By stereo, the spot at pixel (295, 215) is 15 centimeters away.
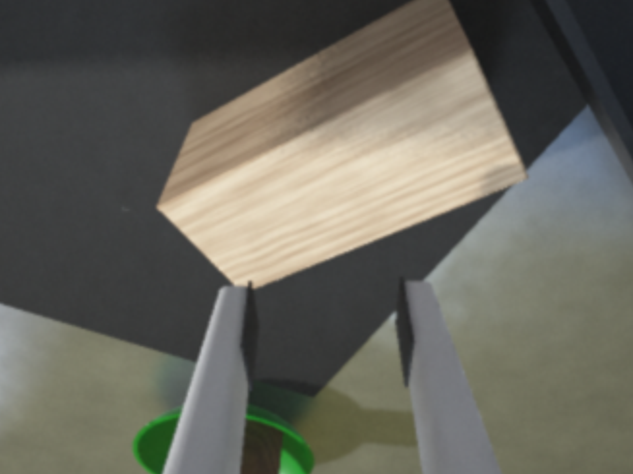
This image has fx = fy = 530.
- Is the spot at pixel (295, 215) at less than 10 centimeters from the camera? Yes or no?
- no
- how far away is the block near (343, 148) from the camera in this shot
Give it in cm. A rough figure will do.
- around 13 centimeters
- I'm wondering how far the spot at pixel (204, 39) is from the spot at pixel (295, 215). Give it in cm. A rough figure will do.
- around 7 centimeters
